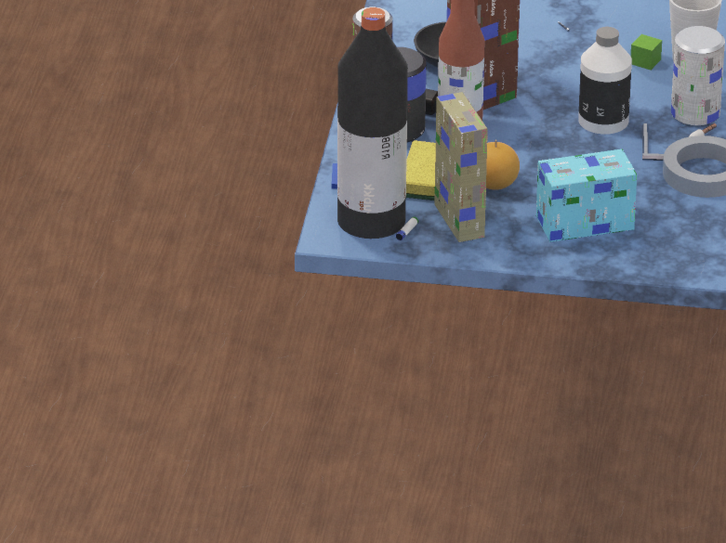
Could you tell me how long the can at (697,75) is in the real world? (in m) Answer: 0.13 metres
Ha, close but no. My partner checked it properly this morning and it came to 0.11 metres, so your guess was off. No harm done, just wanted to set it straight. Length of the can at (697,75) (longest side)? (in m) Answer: 0.11 metres
